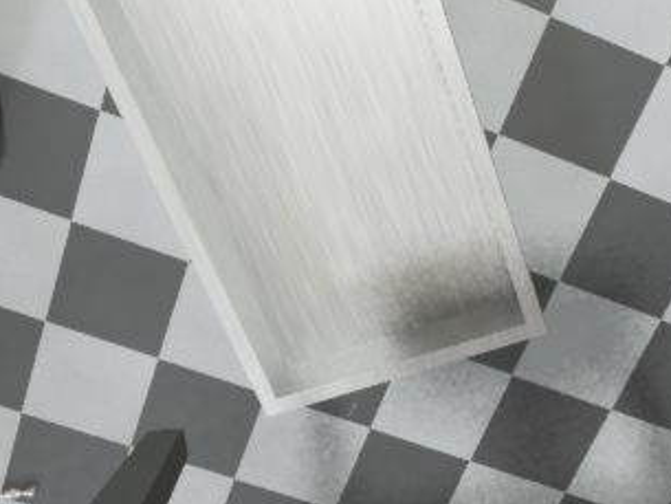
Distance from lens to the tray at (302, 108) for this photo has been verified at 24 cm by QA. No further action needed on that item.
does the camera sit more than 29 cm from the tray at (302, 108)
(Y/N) N.
